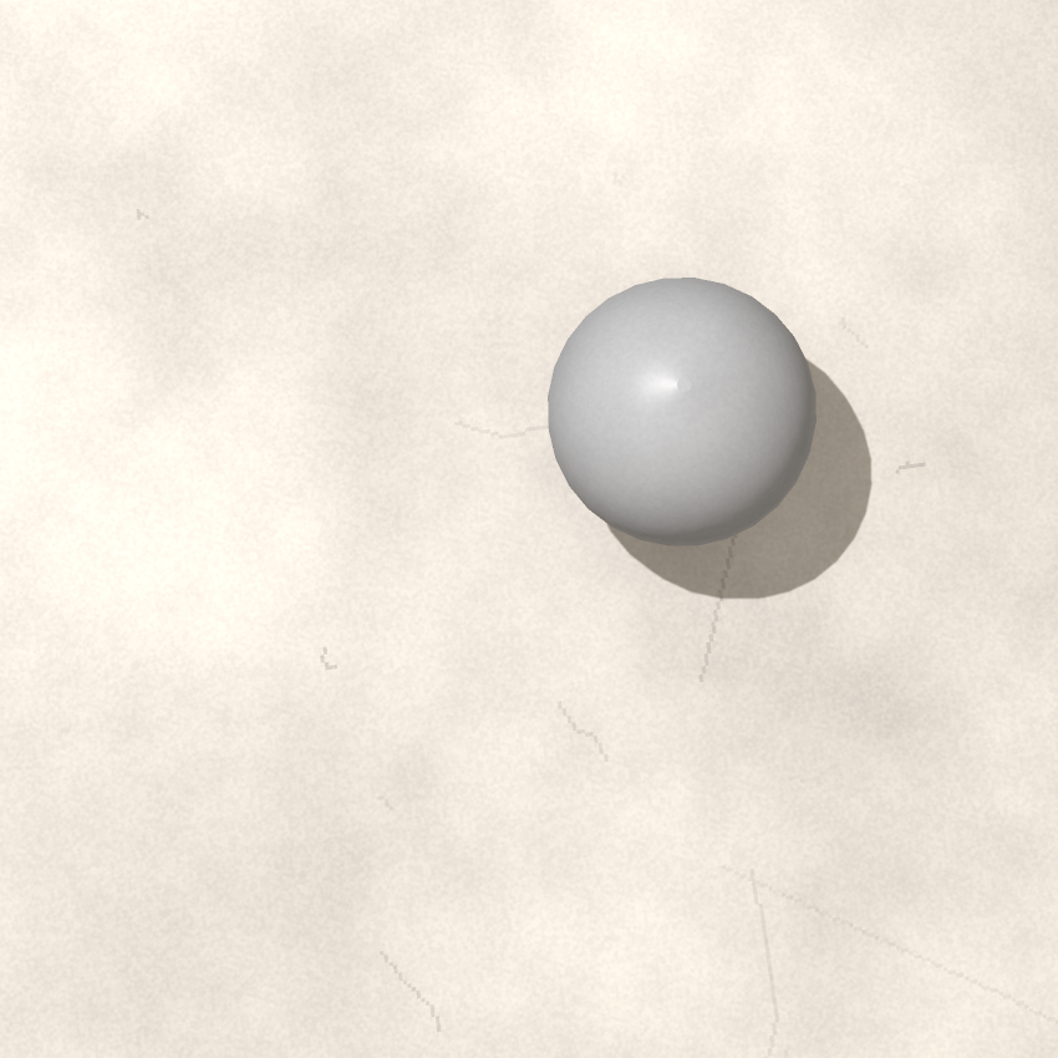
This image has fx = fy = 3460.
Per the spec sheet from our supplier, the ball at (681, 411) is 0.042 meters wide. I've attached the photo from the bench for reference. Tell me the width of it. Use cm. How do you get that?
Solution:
Actual size ≈ 4.2 cm, as given
So the width is 4.2 cm.
